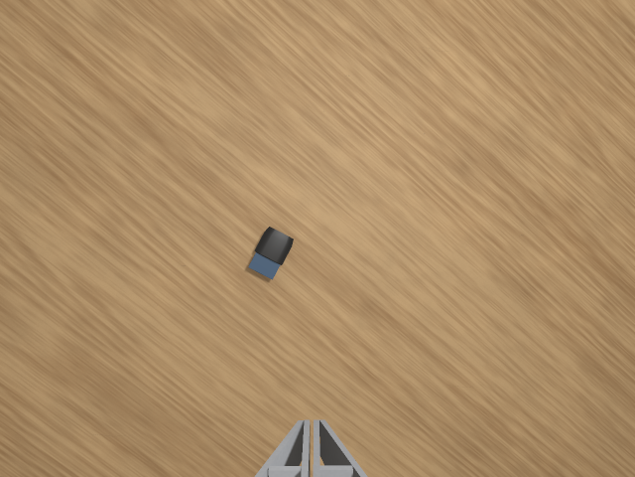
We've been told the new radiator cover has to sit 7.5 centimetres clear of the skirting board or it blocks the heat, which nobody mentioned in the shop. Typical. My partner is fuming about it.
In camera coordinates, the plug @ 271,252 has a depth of 37.2 centimetres.
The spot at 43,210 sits 35.9 centimetres from the camera.
